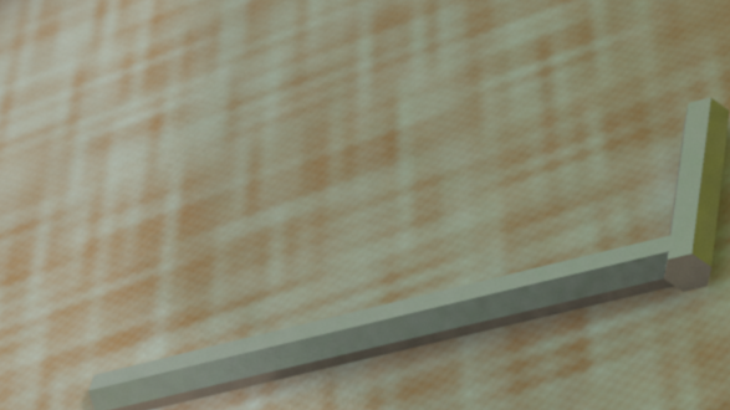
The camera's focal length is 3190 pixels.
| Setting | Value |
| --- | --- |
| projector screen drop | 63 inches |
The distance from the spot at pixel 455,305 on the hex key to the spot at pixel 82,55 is 4 inches.
